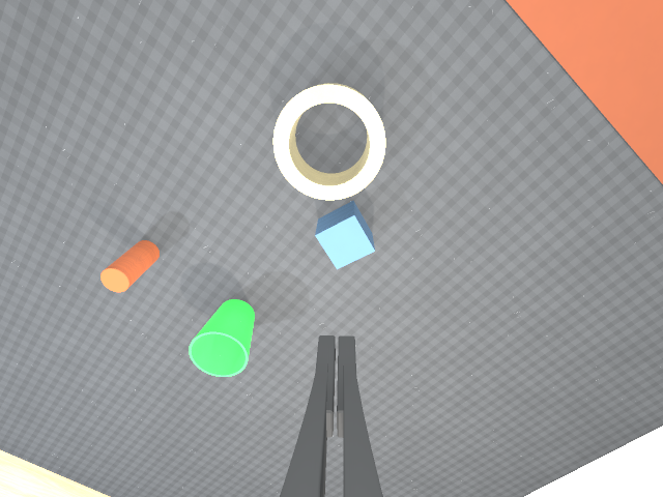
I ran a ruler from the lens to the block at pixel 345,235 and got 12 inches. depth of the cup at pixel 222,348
That's 14.7 inches.
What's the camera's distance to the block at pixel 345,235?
That's given as 12 inches.
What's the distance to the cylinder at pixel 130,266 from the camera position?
The depth is 12.5 inches.
